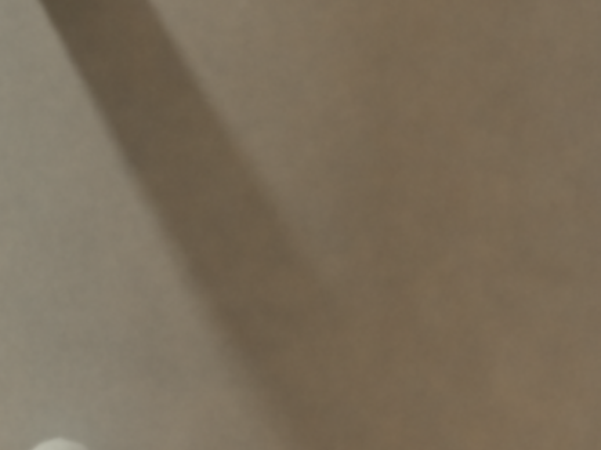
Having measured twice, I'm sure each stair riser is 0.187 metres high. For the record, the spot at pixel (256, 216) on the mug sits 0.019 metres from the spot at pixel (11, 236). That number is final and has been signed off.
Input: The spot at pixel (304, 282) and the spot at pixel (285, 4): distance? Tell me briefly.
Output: 0.019 metres
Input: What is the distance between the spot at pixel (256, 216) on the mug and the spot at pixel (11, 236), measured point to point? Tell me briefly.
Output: It's 0.019 metres.
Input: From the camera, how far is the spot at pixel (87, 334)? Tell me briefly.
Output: The camera is 0.159 metres from the spot at pixel (87, 334).
